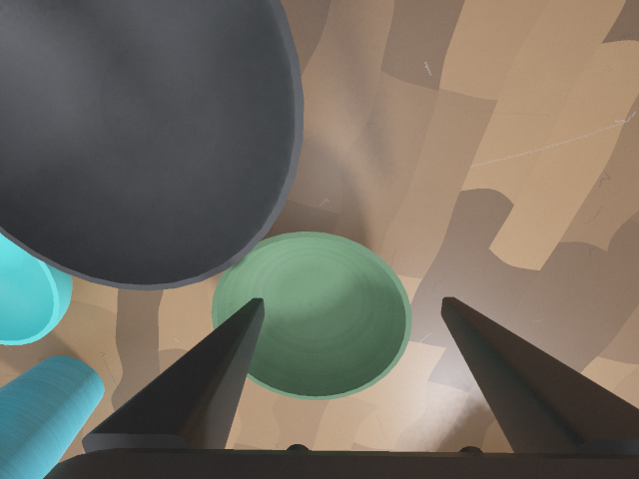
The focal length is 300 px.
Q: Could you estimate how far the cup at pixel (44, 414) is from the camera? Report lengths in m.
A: ~0.176 metres
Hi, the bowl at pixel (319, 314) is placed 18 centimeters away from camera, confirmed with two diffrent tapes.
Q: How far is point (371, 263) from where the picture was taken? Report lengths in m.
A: ~0.15 metres
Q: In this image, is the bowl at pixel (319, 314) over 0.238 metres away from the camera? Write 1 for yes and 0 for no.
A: 0
